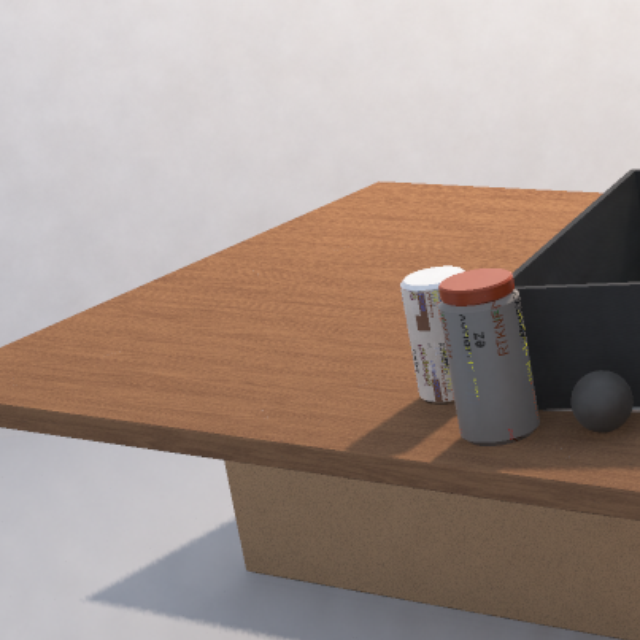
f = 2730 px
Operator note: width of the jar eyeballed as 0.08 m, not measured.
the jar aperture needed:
0.07 m
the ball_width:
0.05 m
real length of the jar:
0.16 m
